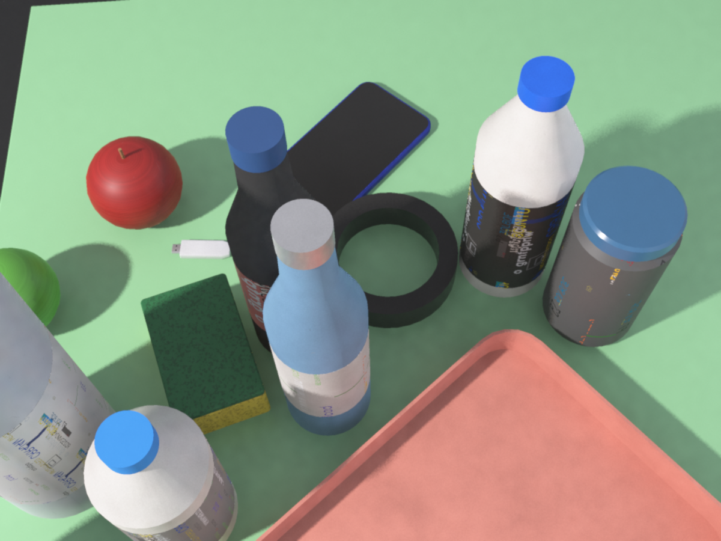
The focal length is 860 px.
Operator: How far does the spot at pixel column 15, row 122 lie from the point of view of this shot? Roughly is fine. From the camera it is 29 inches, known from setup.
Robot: 29 inches
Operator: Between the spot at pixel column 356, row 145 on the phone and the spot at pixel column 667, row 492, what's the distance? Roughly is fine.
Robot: 14 inches
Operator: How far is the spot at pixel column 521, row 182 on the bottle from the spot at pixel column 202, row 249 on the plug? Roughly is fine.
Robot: 11 inches
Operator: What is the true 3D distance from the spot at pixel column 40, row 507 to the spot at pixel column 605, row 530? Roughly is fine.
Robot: 14 inches
